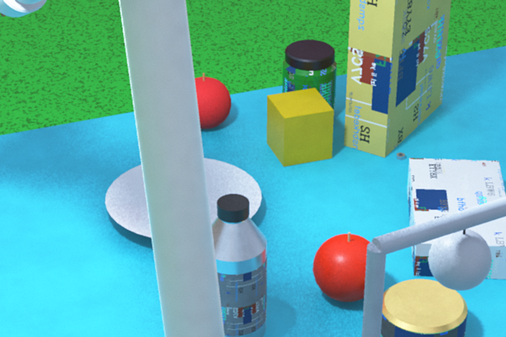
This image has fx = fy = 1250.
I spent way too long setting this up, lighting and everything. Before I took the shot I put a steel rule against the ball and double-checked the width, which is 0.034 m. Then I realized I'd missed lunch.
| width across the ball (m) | 0.034 |
